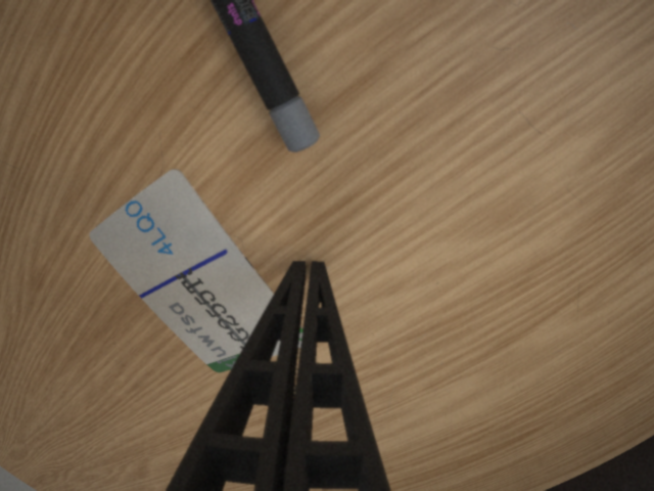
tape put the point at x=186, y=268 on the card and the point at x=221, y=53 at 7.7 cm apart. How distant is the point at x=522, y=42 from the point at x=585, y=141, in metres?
0.038
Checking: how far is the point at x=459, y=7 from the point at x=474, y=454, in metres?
0.235
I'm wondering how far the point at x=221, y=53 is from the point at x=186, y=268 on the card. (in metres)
0.077
